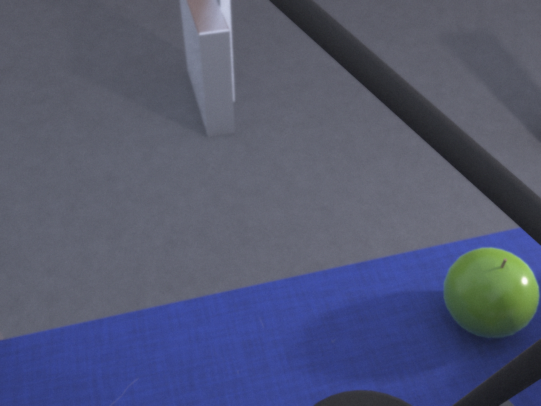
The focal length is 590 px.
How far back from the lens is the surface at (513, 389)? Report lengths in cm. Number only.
25.1
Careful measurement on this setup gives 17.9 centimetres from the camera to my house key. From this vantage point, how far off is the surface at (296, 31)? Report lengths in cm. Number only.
263.8
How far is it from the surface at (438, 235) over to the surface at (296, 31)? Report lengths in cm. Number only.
125.3
